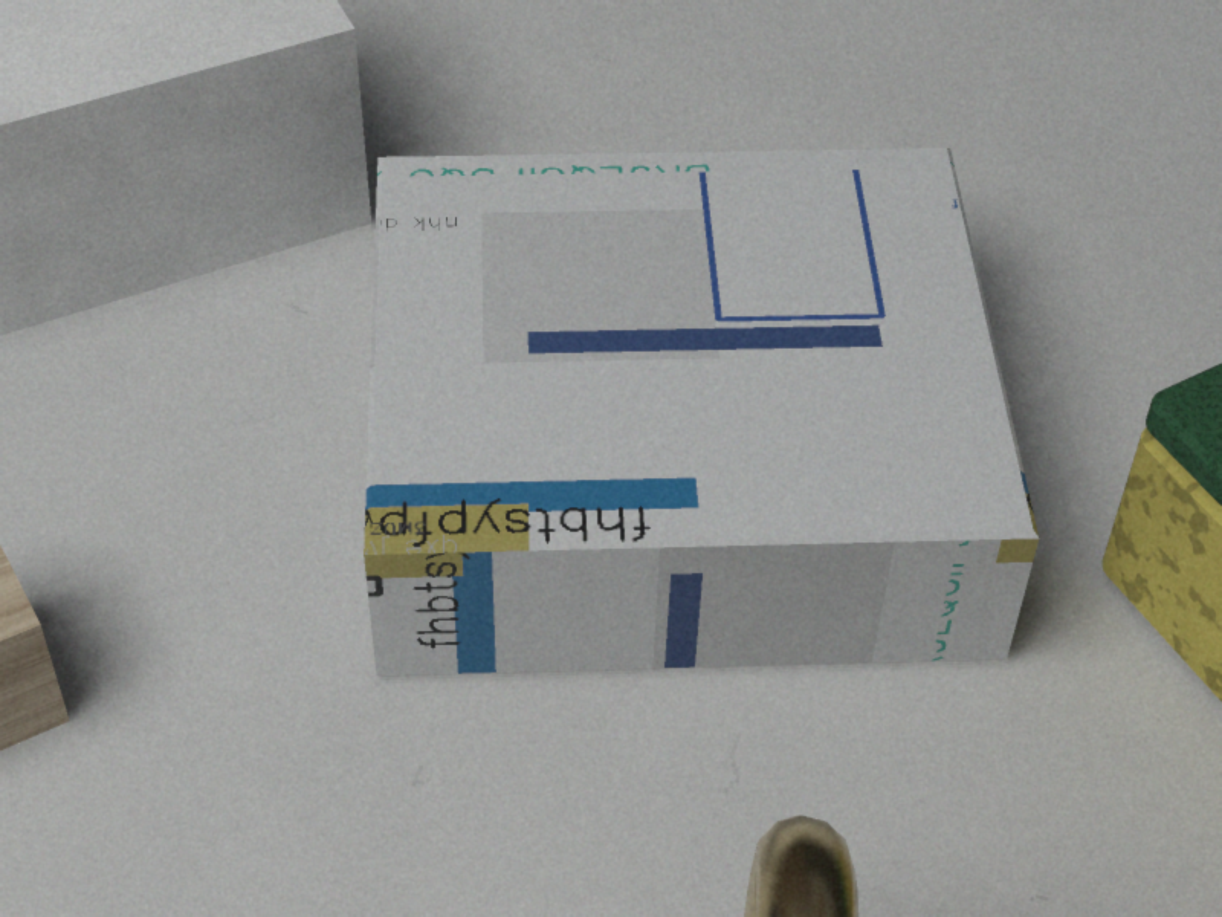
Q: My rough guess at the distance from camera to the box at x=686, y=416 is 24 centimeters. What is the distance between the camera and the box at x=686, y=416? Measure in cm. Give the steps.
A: Real size ≈ 9.1 cm
Endpoints: (368, 416), (1009, 406)
Apparent size = √((1009 - 368)² + (416 - 406)²) = 641 px
Focal length ≈ 2160 px
Depth = focal length · real size / apparent size = 2160 · 9.1 / 641 = 30.7 cm
